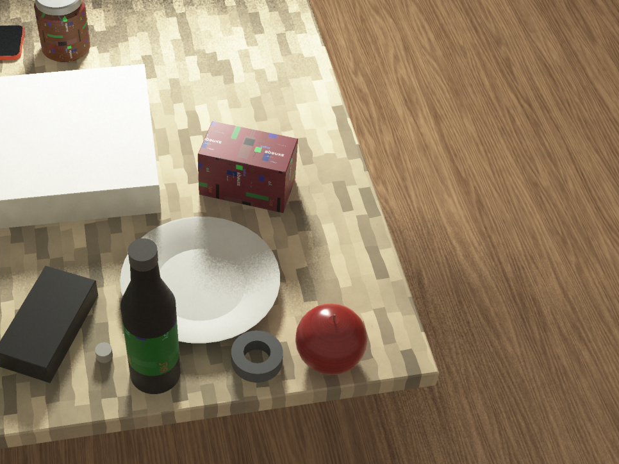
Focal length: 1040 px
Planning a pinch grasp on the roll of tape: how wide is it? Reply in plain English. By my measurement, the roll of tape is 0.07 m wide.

It's 0.07 m, as stated.

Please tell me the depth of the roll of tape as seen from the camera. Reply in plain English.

That's 1.42 m.

